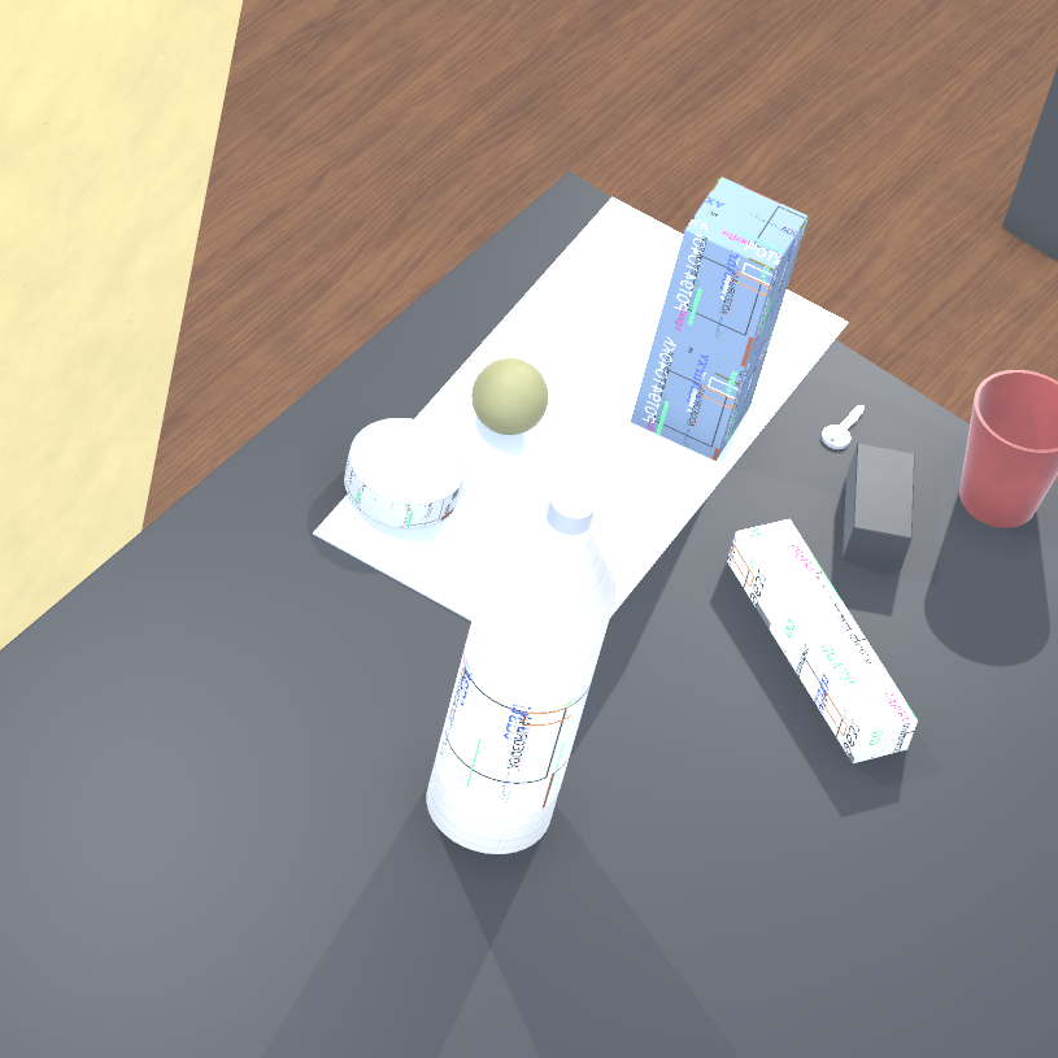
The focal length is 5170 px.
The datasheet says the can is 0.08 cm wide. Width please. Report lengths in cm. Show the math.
0.08 cm can't be right, so I'll go by the picture.
Depth ≈ 372.6 cm
Opposite edges: (348, 459), (460, 487)
Size in pixels = √((460 − 348)² + (487 − 459)²) = 115 px
Physical size = depth × size in pixels / focal length = 372.6 × 115 / 5170 = 8.3 cm
